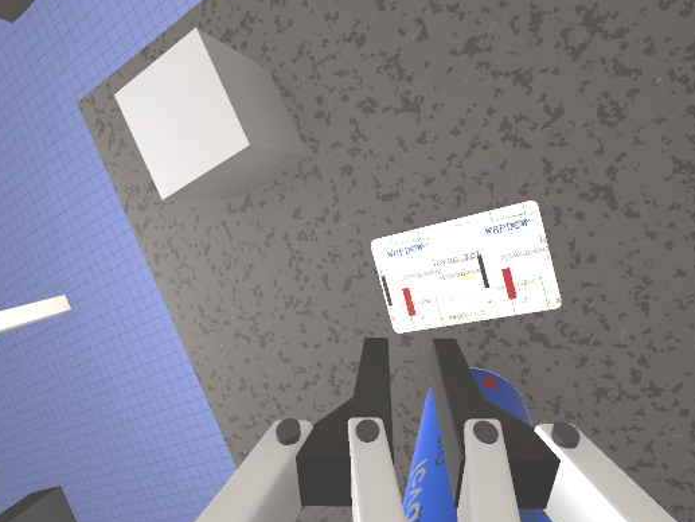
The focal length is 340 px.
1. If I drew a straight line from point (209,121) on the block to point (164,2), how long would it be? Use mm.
Around 1533mm
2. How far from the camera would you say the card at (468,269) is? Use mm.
Around 171mm
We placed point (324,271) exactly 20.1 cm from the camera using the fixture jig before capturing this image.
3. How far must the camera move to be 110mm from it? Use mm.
91mm
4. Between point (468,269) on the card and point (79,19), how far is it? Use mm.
Around 1924mm
